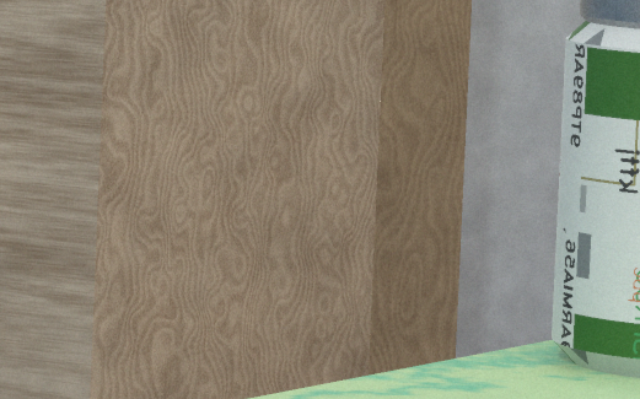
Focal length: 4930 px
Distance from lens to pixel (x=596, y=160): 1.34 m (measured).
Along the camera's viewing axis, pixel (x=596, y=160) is 1.34 m out.
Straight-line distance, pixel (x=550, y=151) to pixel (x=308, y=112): 1.2 m.
